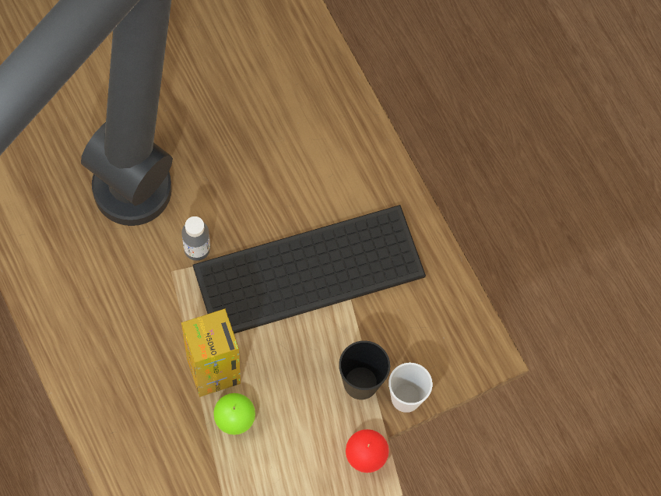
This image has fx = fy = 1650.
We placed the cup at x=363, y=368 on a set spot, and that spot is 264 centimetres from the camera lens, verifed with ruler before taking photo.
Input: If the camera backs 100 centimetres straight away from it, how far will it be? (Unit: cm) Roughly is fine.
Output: 364 centimetres
